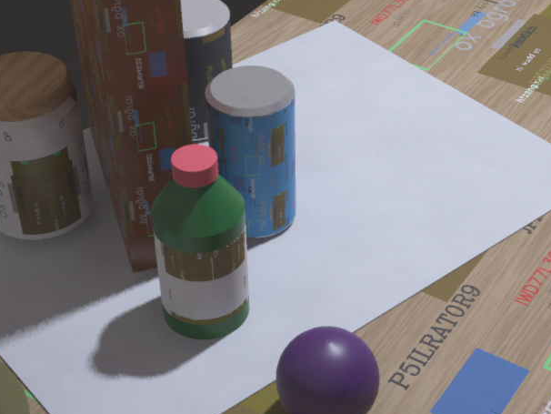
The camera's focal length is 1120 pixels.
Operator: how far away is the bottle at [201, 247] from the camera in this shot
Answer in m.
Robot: Measured from the camera, the bottle at [201, 247] is 0.736 m away.
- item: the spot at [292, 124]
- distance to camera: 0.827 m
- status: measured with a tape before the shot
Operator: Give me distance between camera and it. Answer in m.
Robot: In camera coordinates, the spot at [292, 124] has a depth of 0.827 m.
